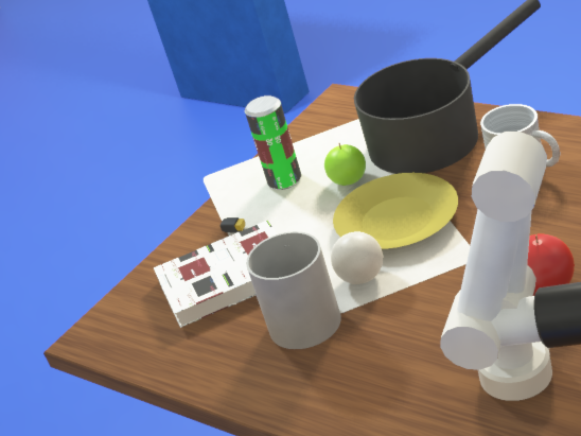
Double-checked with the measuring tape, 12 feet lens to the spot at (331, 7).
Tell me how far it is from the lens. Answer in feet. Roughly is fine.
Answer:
12 feet
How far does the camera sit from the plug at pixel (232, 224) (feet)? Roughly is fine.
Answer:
Approximately 5 feet
